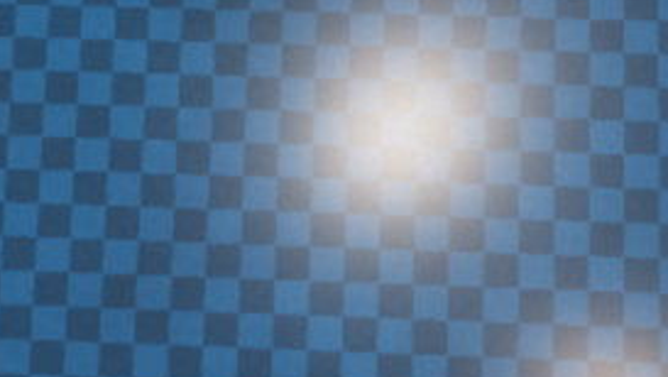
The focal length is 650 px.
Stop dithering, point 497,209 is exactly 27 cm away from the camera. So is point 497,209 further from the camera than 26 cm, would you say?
yes
